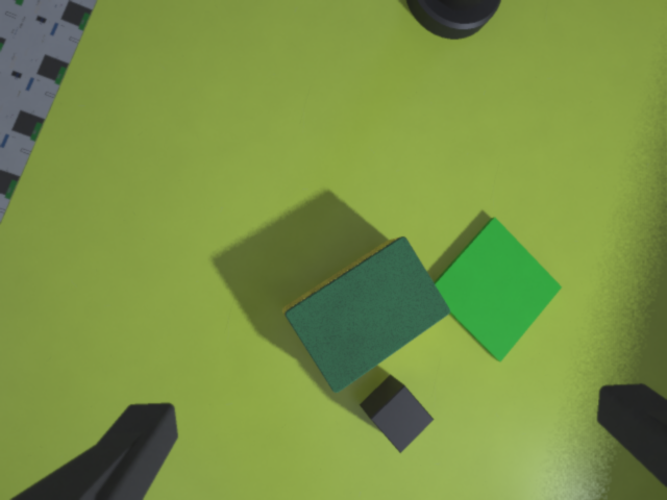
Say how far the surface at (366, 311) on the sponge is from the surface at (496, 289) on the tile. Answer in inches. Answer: around 5.3 inches
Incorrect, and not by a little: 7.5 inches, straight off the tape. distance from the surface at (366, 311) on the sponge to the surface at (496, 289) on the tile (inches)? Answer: 7.5 inches
